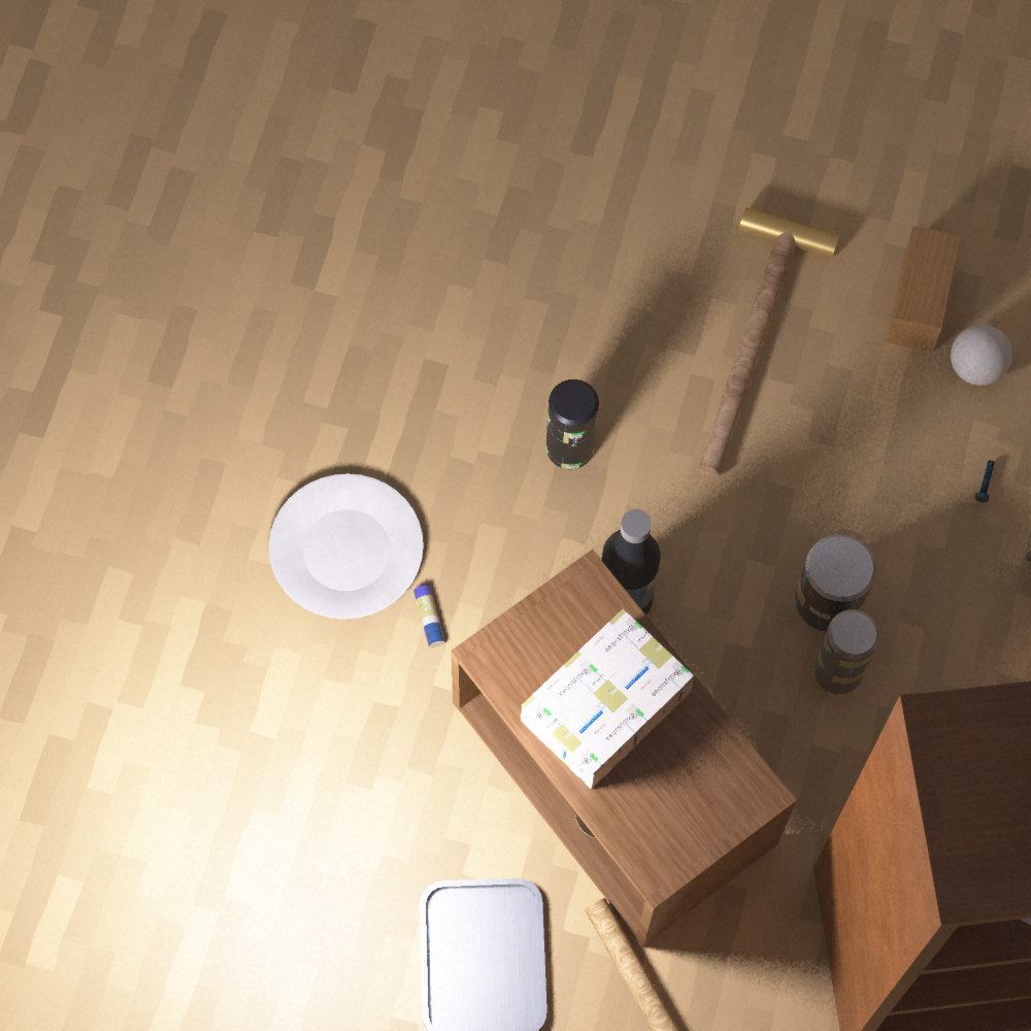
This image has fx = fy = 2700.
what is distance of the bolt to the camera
2.94 metres

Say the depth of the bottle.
2.73 metres

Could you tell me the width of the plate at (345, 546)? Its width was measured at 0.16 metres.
0.16 metres

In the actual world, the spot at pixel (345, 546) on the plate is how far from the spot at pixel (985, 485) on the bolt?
0.68 metres

